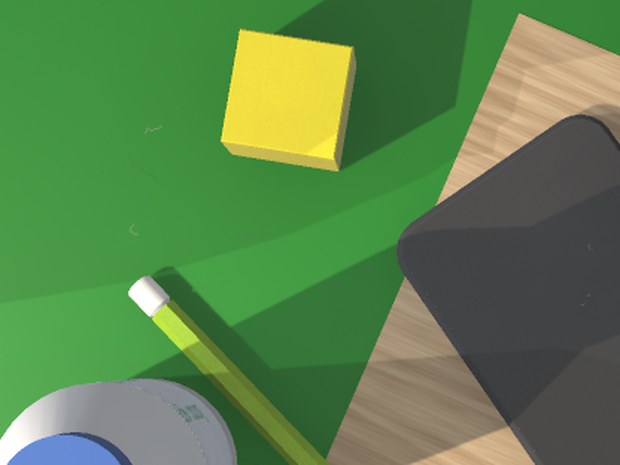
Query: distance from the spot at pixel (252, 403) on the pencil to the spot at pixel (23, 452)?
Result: Measured in 3D, the distance from the spot at pixel (252, 403) on the pencil to the spot at pixel (23, 452) is 12.2 cm.
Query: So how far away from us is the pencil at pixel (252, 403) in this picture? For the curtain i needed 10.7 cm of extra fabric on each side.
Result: The depth of the pencil at pixel (252, 403) is 48.3 cm.
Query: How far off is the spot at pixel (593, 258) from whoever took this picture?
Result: The range from the camera to the spot at pixel (593, 258) is 48 cm.
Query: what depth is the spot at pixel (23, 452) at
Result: Along the camera's viewing axis, the spot at pixel (23, 452) is 37 cm out.
